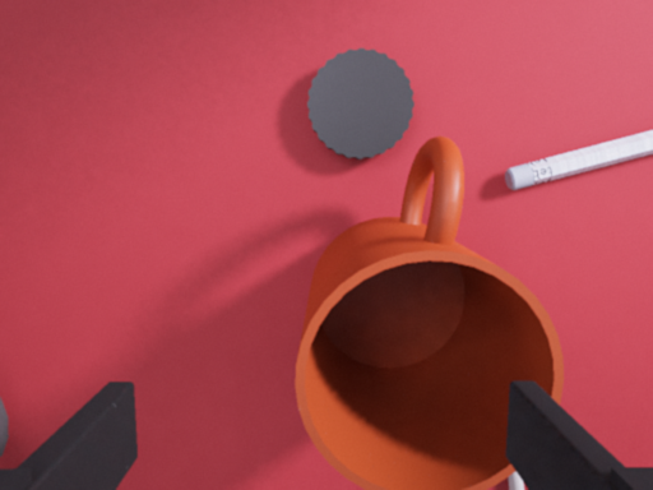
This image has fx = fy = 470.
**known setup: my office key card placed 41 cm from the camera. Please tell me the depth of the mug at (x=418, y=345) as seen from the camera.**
~24.4 cm

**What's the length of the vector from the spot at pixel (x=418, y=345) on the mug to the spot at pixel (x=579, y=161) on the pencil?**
~11.9 cm

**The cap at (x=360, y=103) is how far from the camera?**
~21.8 cm

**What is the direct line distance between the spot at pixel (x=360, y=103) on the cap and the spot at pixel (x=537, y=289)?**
~13.2 cm

